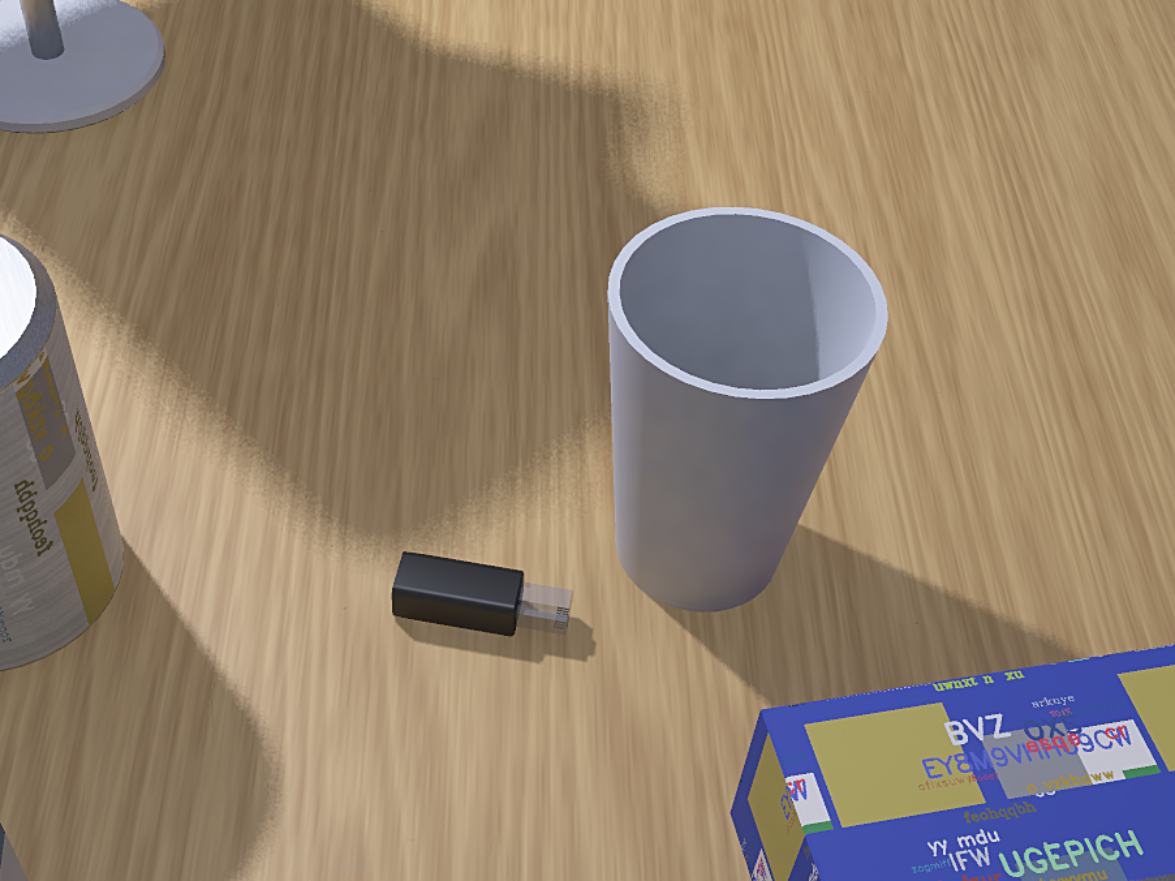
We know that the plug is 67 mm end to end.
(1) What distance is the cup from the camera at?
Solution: That's 499 mm.
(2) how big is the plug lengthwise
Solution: You said it's 67 mm.
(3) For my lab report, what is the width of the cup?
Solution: 83 mm
